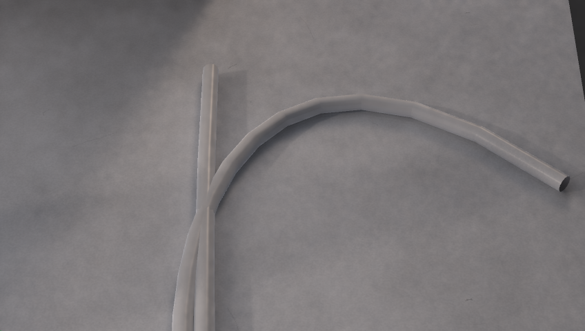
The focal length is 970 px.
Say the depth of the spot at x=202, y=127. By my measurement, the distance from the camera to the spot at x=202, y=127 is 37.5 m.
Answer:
Roughly 37.5 centimeters. The 37.5 m figure must have the wrong number or unit.
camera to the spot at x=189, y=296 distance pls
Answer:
30.8 centimeters.
